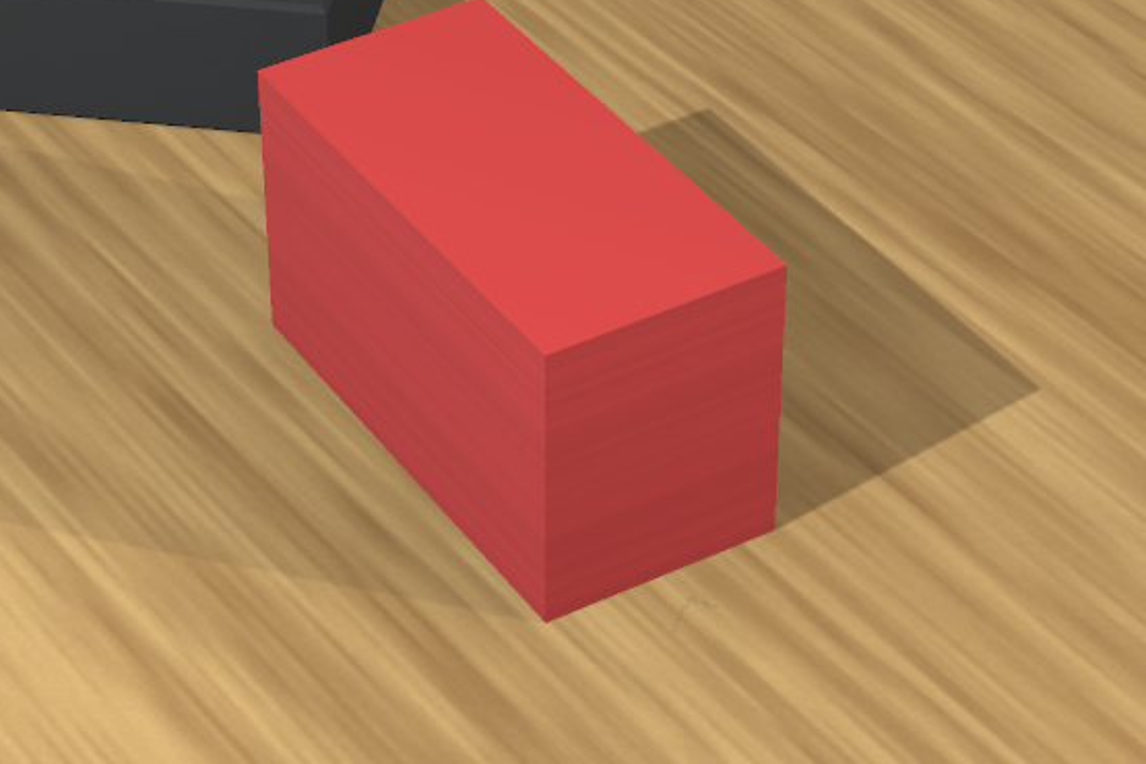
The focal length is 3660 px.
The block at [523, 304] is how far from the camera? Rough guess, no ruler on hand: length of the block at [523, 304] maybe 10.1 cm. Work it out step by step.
True size ~ 7.5 cm
Opposite edges: (308, 54), (751, 538)
Size in the image = sqrt((751 - 308)**2 + (538 - 54)**2) = 656 px
Depth = focal length * true size / size in the image = 3660 * 7.5 / 656 = 41.8 cm
